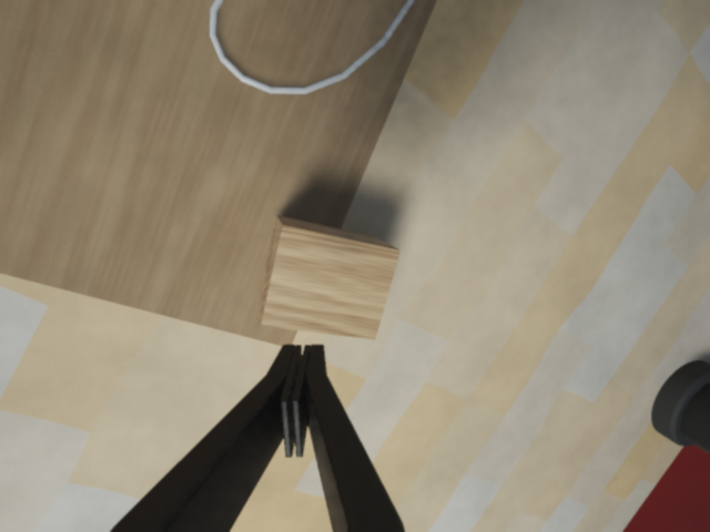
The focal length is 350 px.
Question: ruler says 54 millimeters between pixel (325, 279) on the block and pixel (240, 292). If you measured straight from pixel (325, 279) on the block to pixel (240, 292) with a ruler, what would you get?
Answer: 54 millimeters

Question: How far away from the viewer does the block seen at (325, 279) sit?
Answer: 160 millimeters

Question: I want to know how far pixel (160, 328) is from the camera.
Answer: 179 millimeters

